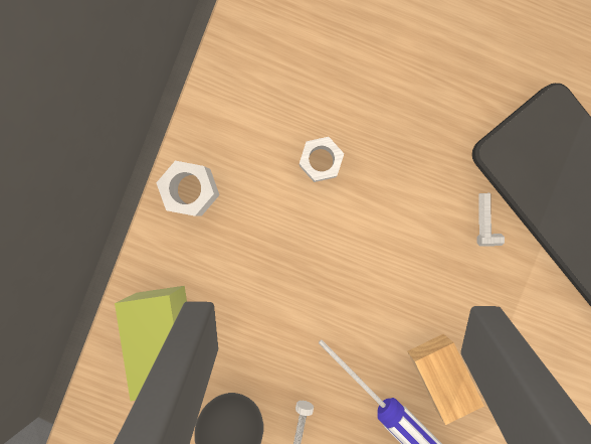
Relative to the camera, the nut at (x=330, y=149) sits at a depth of 0.244 m.
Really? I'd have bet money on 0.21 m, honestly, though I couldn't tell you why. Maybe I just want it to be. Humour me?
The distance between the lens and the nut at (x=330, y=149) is 0.244 m.
